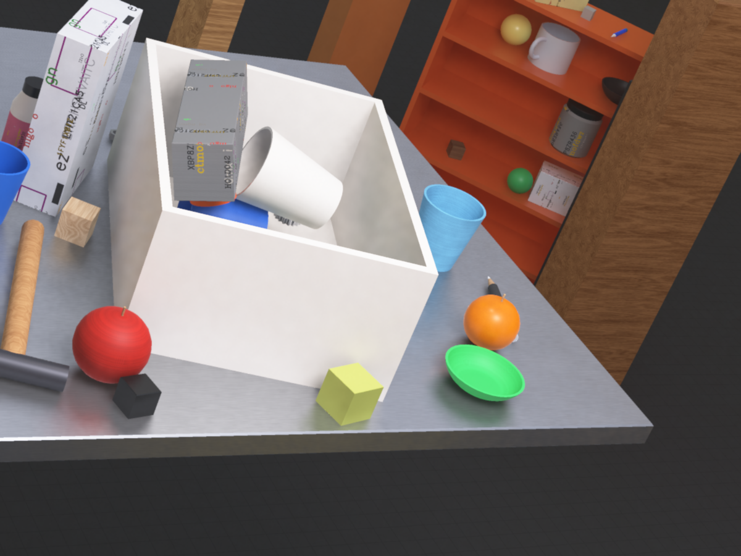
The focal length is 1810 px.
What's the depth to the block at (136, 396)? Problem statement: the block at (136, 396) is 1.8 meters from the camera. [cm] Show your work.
Depth ≈ 180.0 cm, as given
No estimate is needed, so the answer is 180.0 cm.
